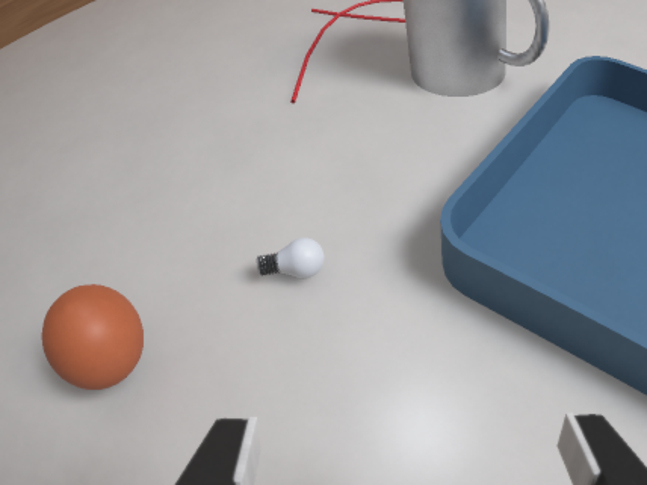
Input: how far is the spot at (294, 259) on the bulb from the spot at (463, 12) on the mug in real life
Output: 0.204 m
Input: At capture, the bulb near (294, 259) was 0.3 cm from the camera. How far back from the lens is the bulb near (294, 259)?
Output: 0.3 cm can't be right. It looks like about 0.302 m.
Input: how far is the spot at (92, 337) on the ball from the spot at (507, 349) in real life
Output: 0.204 m
